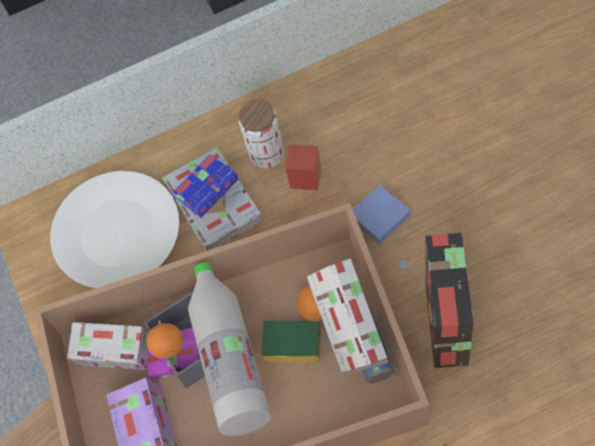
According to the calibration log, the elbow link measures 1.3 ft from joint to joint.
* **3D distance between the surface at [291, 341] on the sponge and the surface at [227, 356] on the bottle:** 0.6 ft.
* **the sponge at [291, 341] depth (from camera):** 6 ft.
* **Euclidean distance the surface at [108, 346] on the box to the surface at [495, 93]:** 3 ft.
